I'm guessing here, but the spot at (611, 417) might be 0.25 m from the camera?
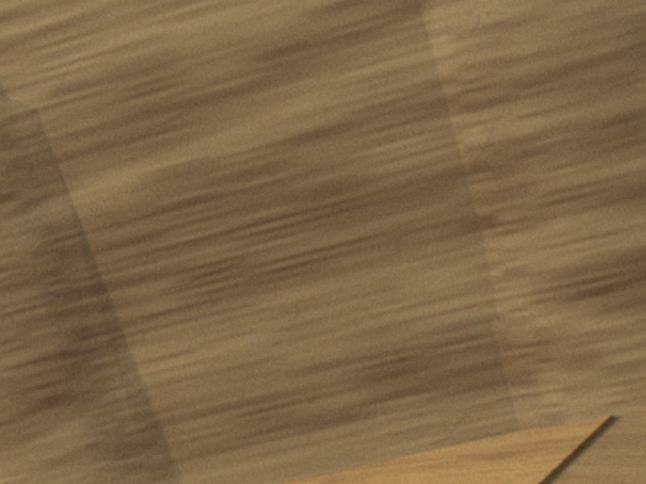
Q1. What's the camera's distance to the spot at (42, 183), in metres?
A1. 0.591 m

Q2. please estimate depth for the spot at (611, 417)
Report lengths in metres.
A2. 1.031 m

